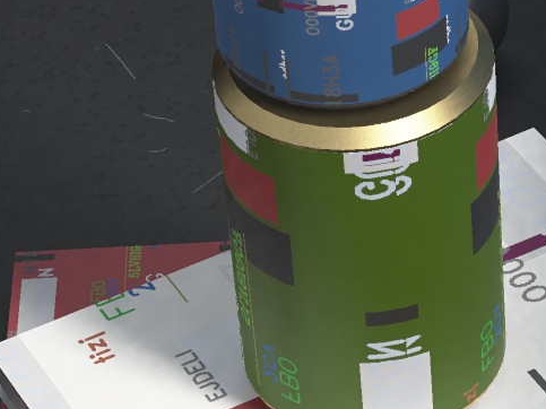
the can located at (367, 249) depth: 88.2 centimeters
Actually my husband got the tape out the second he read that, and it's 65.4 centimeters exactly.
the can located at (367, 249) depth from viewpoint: 65.4 centimeters
